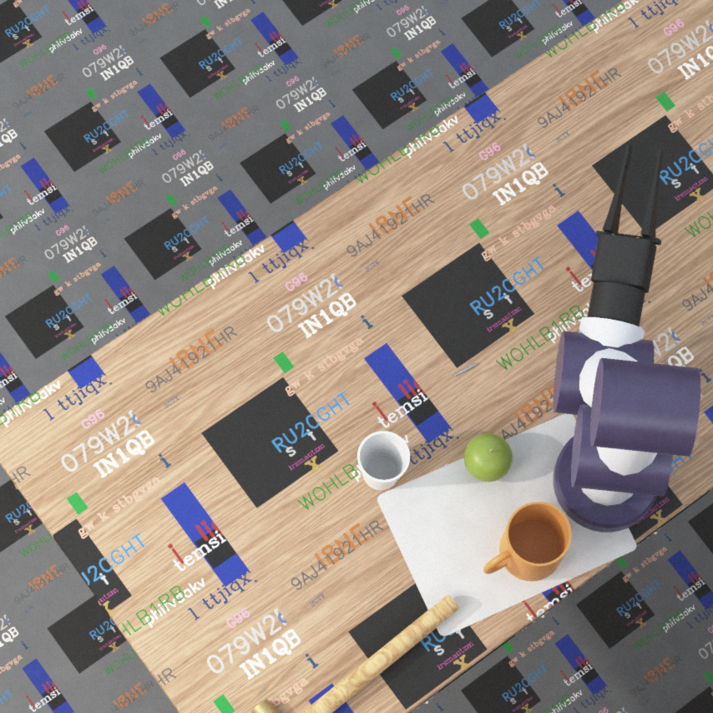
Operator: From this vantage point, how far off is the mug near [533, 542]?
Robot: ~3.19 meters
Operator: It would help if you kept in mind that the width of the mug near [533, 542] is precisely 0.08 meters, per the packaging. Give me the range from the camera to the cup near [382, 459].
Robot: ~3.01 meters
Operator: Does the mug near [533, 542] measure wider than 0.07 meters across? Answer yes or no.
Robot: yes
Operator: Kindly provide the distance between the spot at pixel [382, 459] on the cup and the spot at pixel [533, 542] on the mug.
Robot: ~0.22 meters
